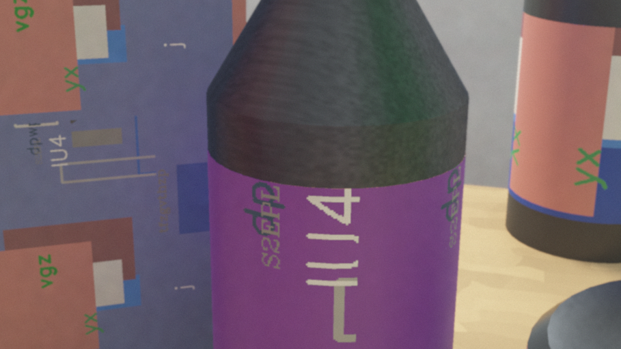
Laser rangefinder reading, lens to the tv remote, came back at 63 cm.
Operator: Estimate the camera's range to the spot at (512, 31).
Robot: 71.3 cm.
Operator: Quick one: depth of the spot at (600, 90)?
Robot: 29.8 cm.
